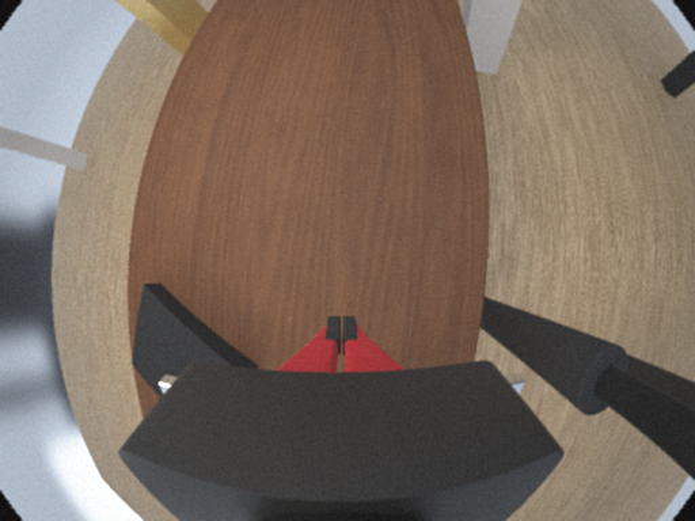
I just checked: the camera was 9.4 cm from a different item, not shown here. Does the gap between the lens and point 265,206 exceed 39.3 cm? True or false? False
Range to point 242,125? 29.2 cm
